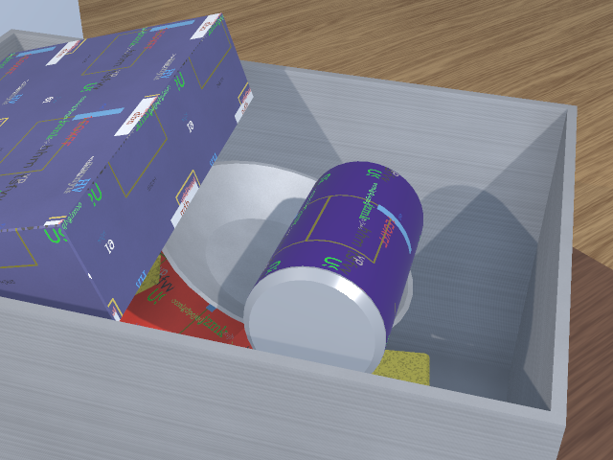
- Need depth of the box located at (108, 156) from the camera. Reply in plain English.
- The camera is separated from the box located at (108, 156) by 15.4 inches.
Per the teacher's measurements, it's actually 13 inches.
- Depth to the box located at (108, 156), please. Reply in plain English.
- The distance from the camera to the box located at (108, 156) is 13 inches.
